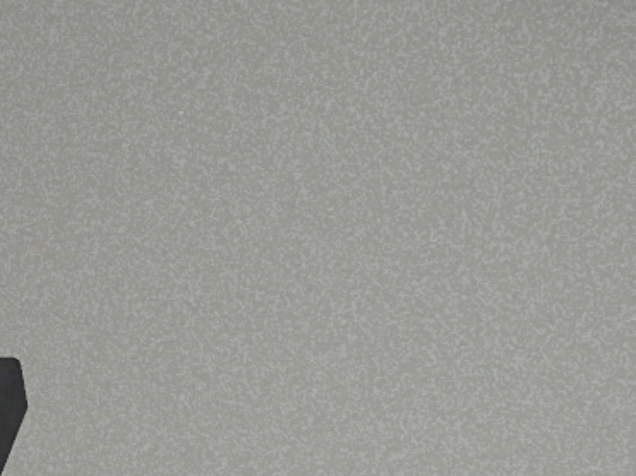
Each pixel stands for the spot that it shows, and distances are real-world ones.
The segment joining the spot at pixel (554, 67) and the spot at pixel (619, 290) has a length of 2.8 inches.
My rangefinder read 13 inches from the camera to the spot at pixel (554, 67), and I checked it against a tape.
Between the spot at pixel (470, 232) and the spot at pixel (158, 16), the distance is 5.2 inches.
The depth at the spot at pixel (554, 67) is 13 inches.
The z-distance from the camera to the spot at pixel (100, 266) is 15.4 inches.
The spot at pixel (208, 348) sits 15.2 inches from the camera.
